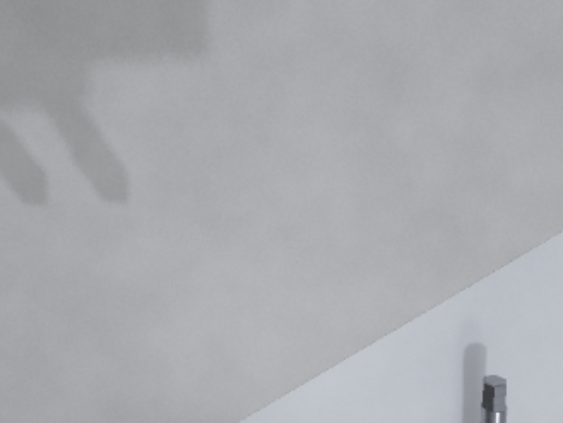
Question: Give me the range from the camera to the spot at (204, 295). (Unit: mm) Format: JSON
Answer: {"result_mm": 190}

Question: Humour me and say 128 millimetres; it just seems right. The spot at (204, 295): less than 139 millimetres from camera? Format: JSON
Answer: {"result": false}

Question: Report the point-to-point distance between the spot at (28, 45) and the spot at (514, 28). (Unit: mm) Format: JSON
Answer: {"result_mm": 148}

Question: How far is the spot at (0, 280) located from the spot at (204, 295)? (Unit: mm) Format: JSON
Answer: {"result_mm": 68}

